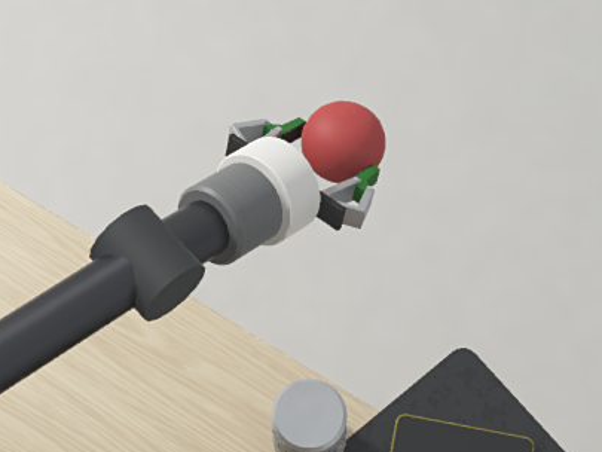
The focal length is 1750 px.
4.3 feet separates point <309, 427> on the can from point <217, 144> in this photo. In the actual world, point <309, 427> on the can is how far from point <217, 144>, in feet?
Based on your figure, 4.3 feet.
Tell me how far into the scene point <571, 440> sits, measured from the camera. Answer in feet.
The depth is 10.1 feet.
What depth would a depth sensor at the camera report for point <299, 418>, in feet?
It's 6.7 feet away.
